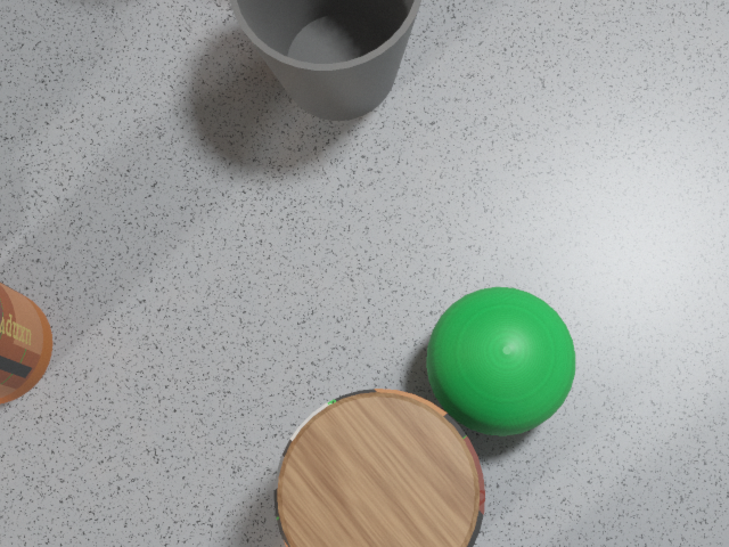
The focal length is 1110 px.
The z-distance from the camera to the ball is 0.468 metres.
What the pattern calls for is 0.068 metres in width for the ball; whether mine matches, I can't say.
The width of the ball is 0.064 metres.
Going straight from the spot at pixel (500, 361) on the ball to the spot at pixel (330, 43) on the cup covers 0.198 metres.
